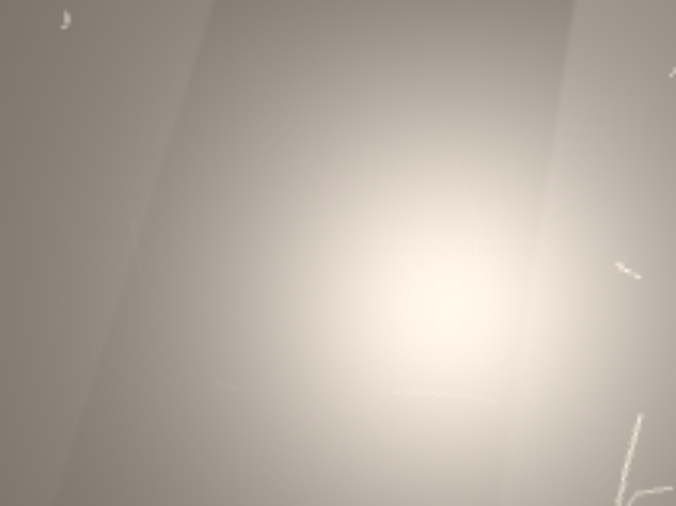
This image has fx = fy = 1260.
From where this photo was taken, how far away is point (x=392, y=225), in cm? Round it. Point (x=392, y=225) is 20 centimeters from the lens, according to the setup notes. 20 centimeters
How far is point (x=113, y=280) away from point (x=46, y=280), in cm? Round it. roughly 1 centimeter
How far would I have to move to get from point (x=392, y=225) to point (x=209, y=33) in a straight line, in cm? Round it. roughly 4 centimeters
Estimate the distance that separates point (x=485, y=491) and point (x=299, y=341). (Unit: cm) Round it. roughly 4 centimeters
